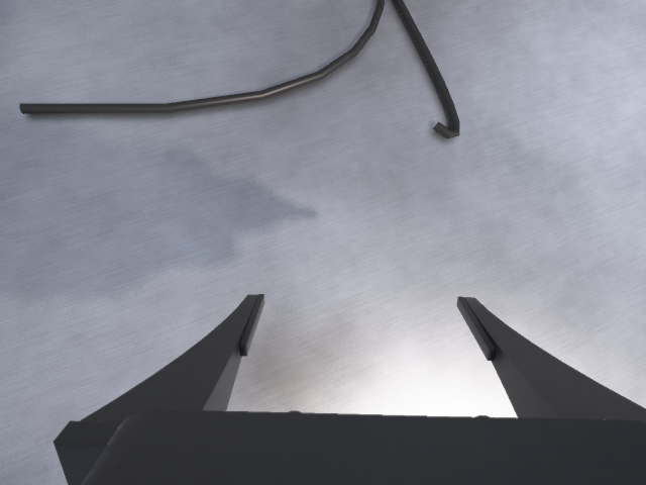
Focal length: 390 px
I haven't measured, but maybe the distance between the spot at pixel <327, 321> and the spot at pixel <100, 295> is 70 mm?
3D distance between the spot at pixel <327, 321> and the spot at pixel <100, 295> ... 122 mm
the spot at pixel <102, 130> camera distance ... 224 mm
